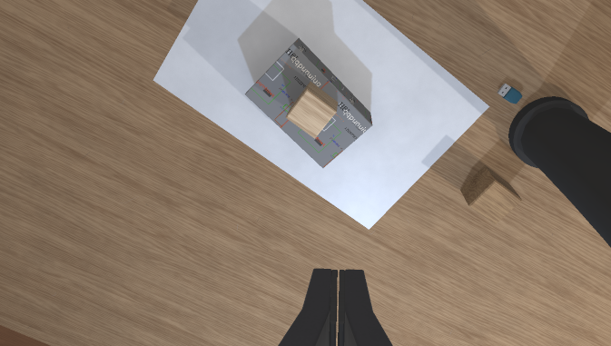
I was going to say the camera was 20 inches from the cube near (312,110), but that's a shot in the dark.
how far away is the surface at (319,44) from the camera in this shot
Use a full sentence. Relative to the camera, the surface at (319,44) sits at a depth of 18.6 inches.
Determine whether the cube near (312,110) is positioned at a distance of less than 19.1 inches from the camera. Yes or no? Yes
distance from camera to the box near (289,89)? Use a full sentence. The box near (289,89) has a depth from the camera of 17.6 inches.
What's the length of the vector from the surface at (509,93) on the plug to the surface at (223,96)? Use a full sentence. Between the surface at (509,93) on the plug and the surface at (223,96), the distance is 14 inches.
